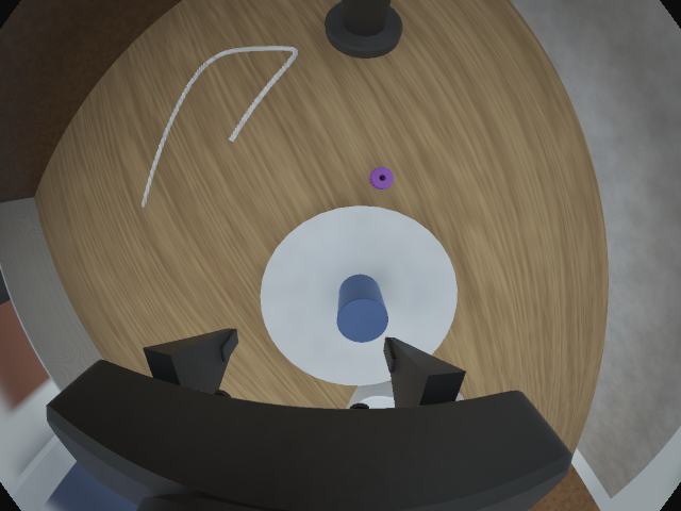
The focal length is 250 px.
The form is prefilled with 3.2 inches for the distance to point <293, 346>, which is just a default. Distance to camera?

12 inches.

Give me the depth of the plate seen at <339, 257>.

11.2 inches.

